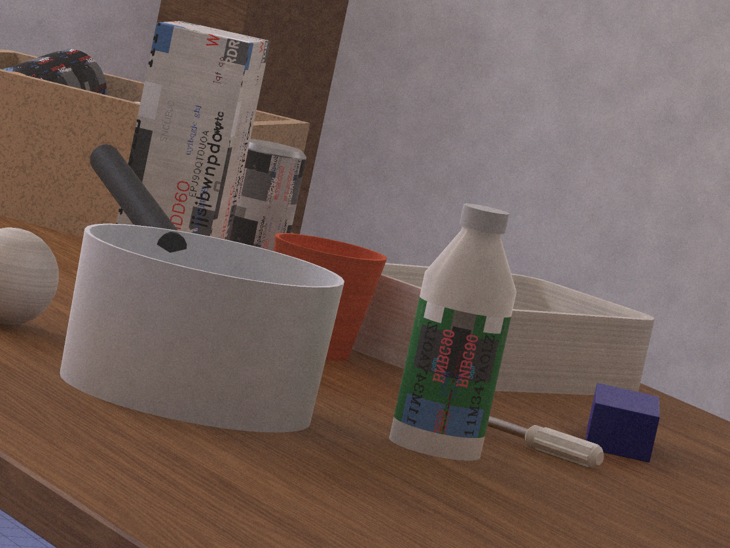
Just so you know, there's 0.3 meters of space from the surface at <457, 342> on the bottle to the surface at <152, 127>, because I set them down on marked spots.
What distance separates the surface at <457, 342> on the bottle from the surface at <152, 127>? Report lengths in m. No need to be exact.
0.3 meters.
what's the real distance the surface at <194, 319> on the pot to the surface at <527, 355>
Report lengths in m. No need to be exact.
Approx. 0.4 meters.
